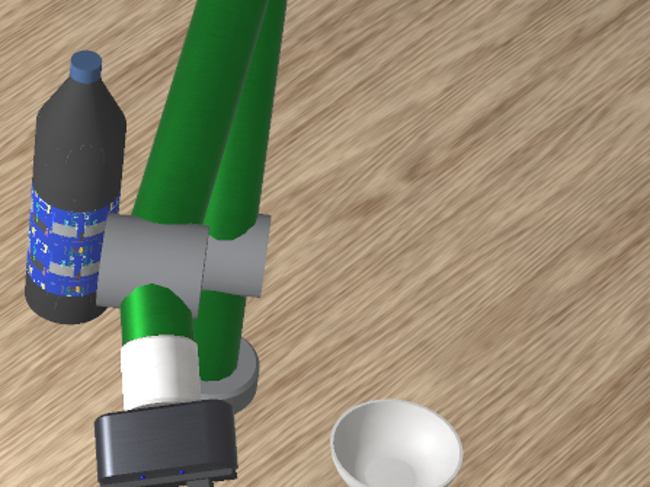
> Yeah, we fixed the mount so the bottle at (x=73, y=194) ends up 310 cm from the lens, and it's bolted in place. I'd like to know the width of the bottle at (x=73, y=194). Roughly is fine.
8 cm
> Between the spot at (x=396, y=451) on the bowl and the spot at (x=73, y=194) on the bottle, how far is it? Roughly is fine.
40 cm
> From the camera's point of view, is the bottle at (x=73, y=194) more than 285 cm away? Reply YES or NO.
YES
